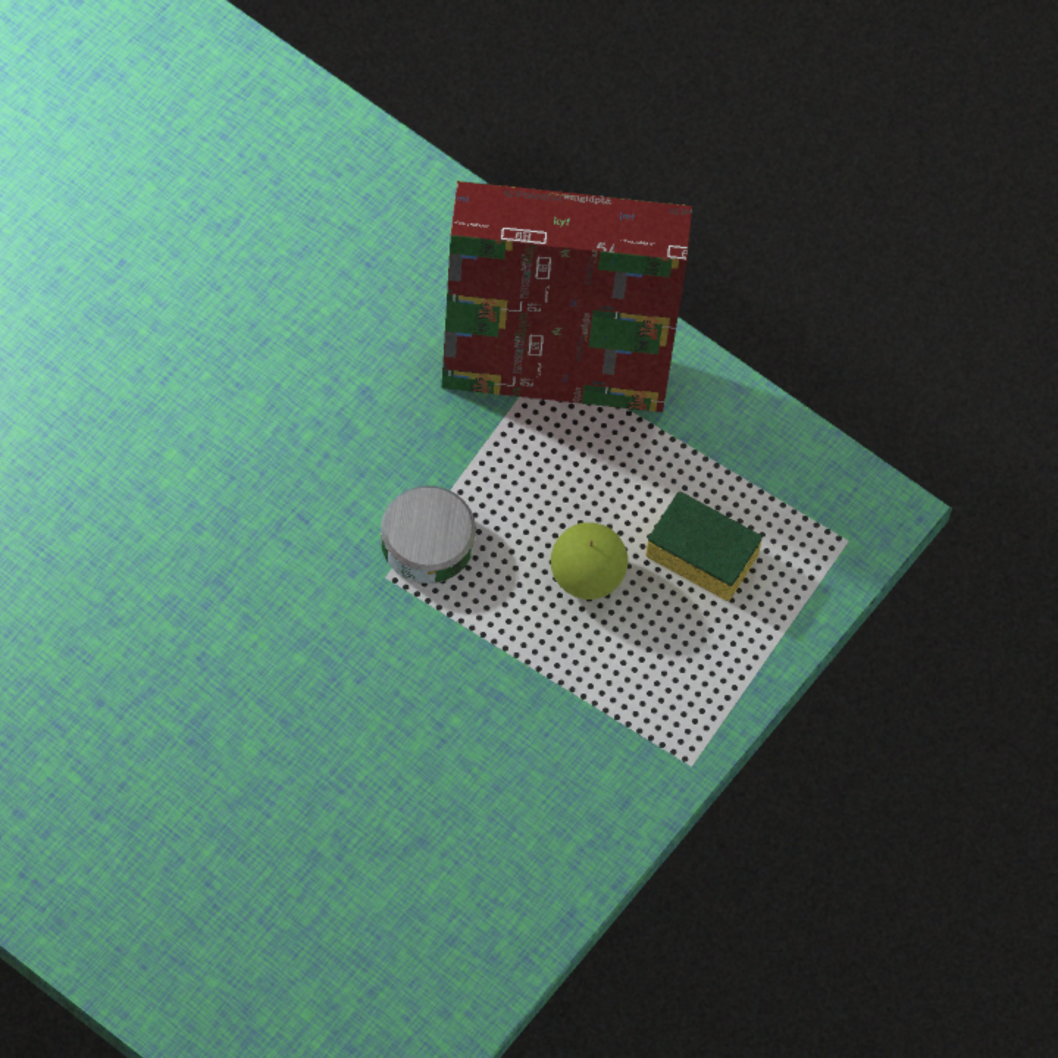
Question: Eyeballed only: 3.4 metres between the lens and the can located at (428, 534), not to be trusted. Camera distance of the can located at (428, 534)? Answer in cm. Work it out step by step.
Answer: True span ≈ 8.4 cm
Edge pixels: (381, 534), (475, 534)
Span in the image = 475 − 381 = 94 px
Focal length ≈ 4510 px
Depth = focal length × true span ÷ span in the image = 4510 × 8.4 ÷ 94 = 403.0 cm
